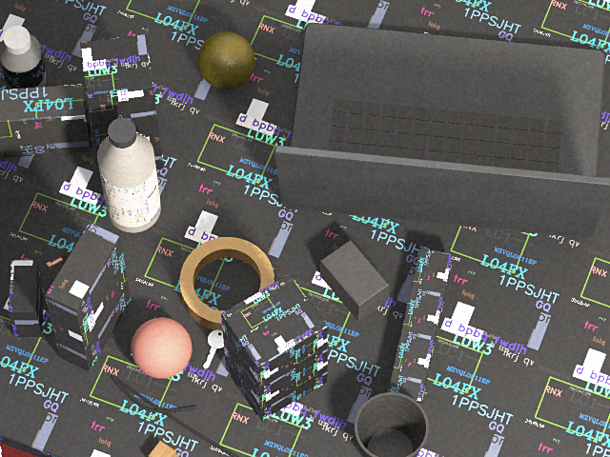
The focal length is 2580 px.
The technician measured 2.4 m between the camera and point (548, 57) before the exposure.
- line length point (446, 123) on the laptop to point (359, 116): 0.08 m
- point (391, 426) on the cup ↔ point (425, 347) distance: 0.07 m
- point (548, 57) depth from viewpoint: 2.4 m
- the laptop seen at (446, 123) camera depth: 2.37 m
